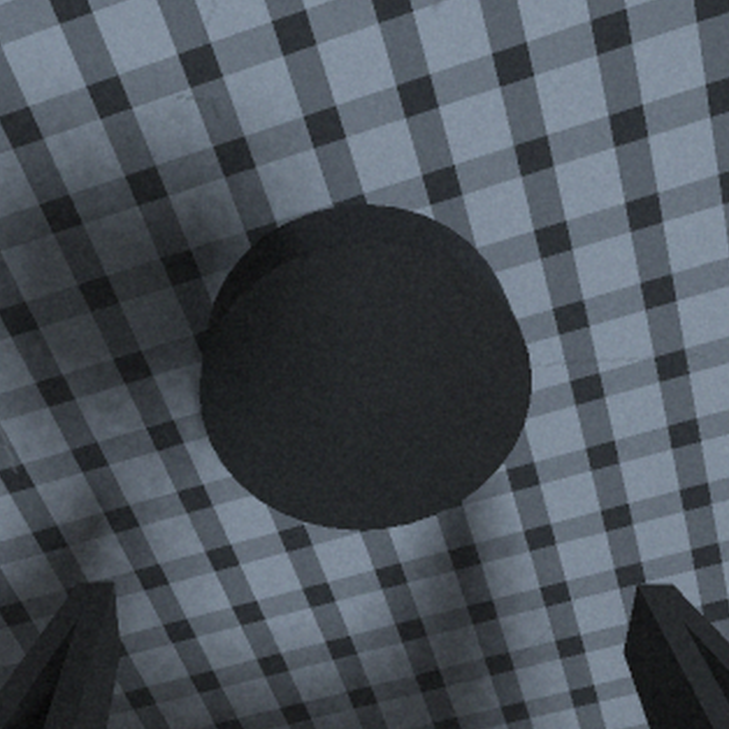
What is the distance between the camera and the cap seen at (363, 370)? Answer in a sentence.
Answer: Relative to the camera, the cap seen at (363, 370) sits at a depth of 17.4 cm.
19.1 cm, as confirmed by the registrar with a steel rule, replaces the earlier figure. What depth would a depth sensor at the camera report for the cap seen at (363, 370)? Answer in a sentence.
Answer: The cap seen at (363, 370) sits 19.1 cm from the camera.
